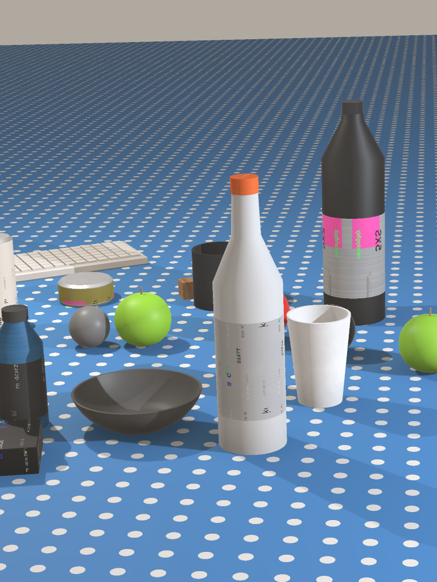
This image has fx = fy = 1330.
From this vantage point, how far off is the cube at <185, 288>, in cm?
203 cm
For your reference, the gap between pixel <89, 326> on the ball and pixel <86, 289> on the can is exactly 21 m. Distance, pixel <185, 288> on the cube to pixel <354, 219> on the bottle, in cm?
32 cm
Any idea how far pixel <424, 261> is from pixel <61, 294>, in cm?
61 cm
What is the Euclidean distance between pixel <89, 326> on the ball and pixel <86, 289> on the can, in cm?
Roughly 21 cm. The 21 m figure must have the wrong number or unit.
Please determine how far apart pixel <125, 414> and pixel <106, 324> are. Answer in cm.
36 cm
